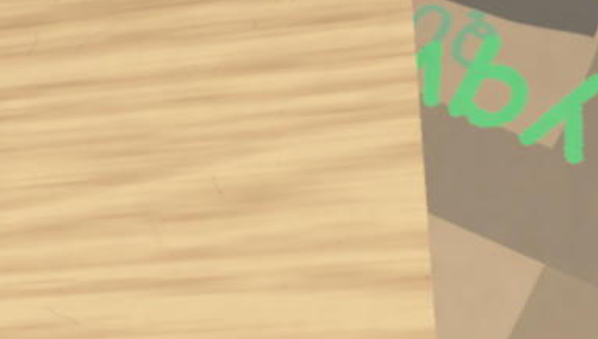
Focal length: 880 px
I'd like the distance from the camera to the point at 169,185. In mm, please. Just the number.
235
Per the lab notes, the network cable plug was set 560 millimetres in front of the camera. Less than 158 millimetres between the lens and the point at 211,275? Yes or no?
No.
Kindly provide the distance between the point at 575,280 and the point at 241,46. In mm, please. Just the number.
111
